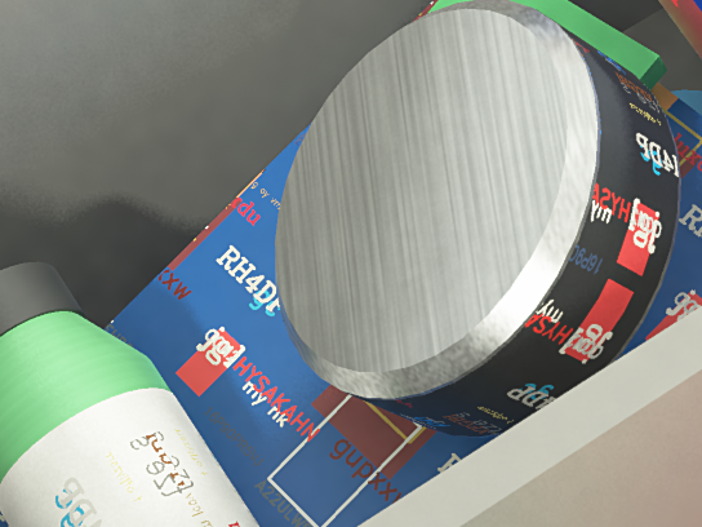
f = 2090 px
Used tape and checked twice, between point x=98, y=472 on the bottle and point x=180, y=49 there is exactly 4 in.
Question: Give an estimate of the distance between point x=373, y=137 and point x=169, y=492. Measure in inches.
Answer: Going straight from point x=373, y=137 to point x=169, y=492 covers 3 in.

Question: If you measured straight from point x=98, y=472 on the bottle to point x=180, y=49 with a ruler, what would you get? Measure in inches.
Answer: Point x=98, y=472 on the bottle and point x=180, y=49 are 4 in apart.

